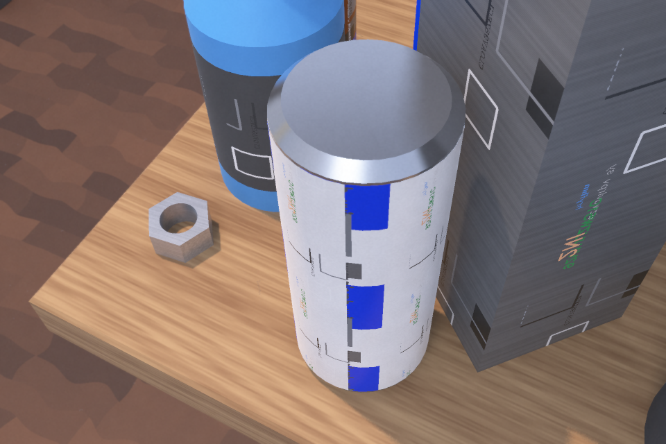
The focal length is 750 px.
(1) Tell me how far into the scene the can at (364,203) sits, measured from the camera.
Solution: 190 mm
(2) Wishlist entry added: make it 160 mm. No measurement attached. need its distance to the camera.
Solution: 190 mm
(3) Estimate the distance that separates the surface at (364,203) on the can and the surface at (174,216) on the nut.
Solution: 166 mm
